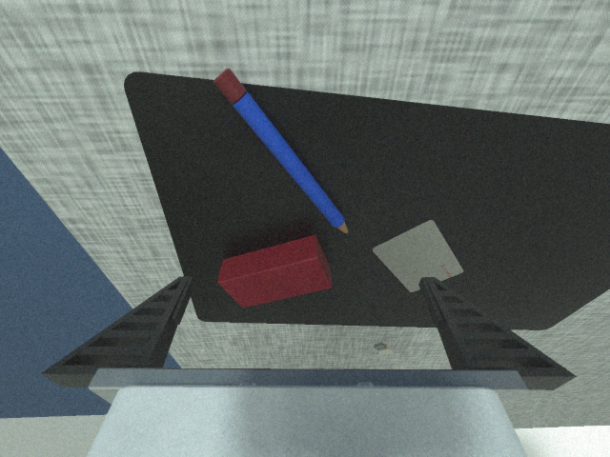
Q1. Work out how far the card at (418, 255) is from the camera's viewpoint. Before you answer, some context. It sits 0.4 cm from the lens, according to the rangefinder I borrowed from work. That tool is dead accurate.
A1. About 23.5 cm, going by the photo. Is 0.4 cm a typo?

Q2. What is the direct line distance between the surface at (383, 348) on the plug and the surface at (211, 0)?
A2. 38.4 cm

